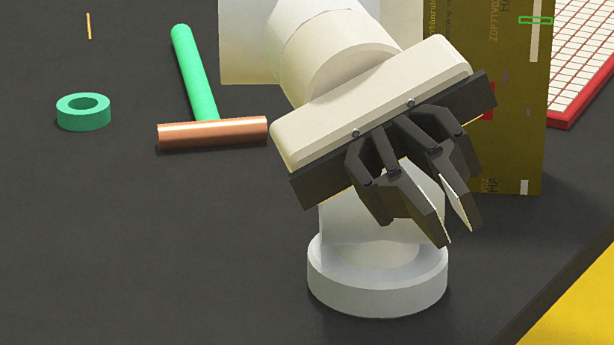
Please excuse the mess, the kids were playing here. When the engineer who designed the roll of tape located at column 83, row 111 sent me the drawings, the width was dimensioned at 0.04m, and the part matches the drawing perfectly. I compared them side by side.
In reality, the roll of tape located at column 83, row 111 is 0.04m wide.
